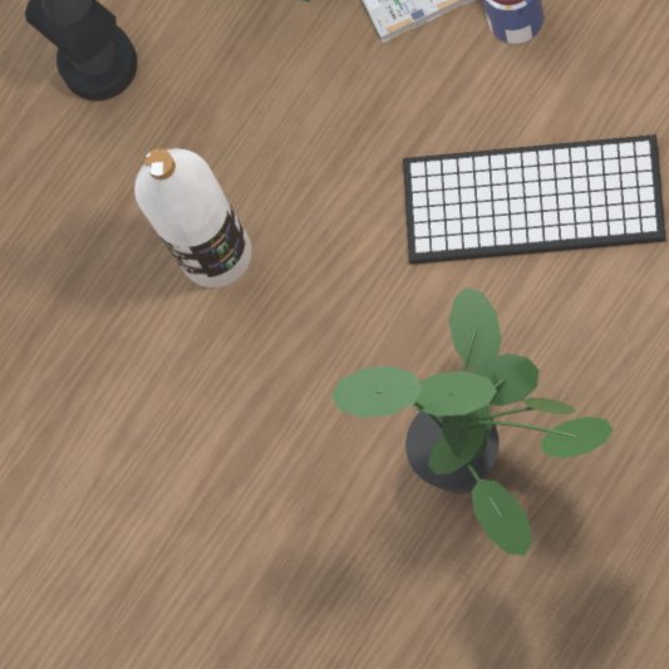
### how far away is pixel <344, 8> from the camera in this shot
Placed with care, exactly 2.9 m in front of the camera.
2.9 m from the camera.

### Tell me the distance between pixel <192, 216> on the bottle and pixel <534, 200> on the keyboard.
I get 0.43 m.

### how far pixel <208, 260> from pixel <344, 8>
Straight line: 0.39 m.

